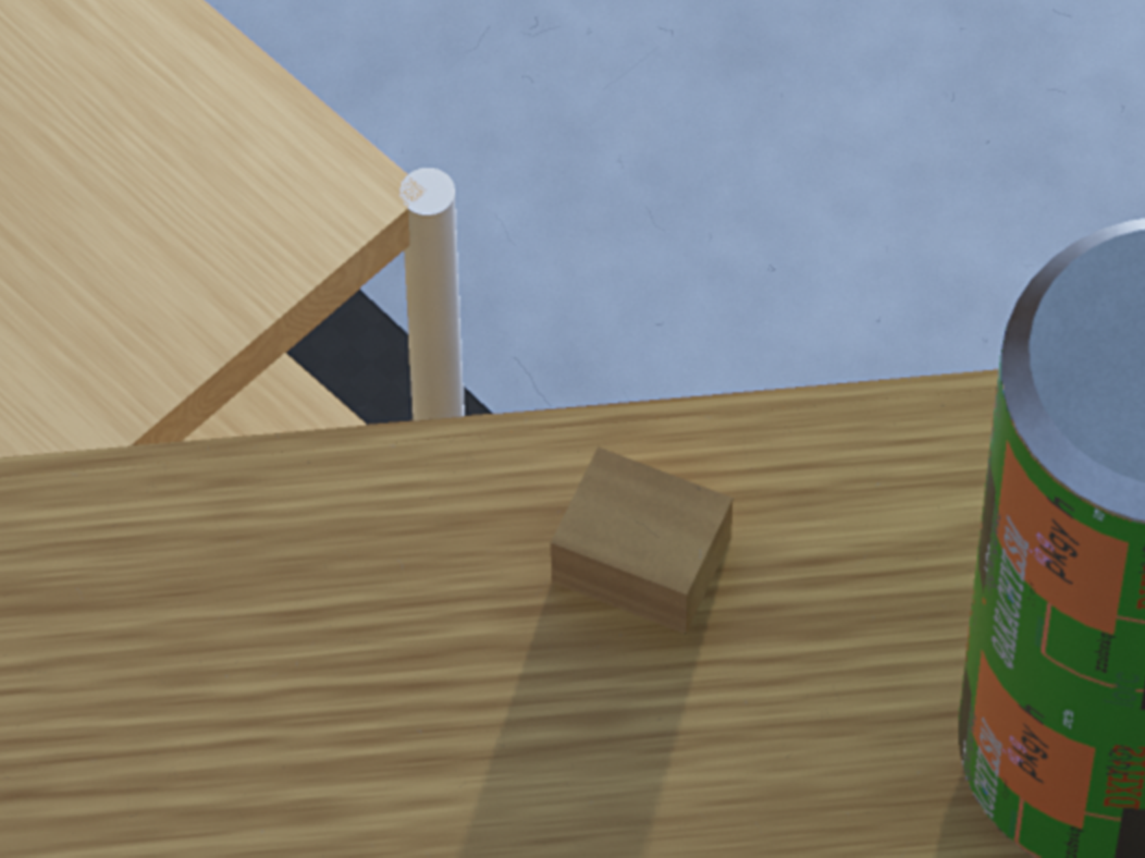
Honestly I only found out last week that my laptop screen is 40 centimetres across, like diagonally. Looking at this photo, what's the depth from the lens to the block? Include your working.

Real size ≈ 2.8 cm
Opposite edges: (567, 511), (717, 569)
Size in pixels = √((717 - 567)² + (569 - 511)²) = 161 px
Focal length ≈ 5960 px
Distance from the camera = focal length × real size / size in pixels = 5960 × 2.8 / 161 = 103.7 cm
